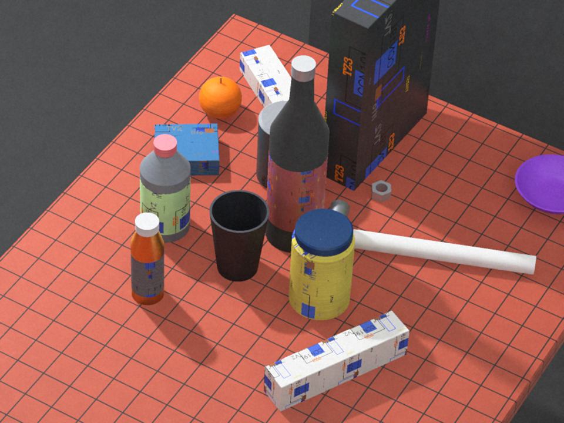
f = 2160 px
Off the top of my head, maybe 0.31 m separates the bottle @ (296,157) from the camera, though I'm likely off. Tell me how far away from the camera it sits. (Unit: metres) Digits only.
2.73
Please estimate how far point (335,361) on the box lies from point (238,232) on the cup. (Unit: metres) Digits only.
0.21
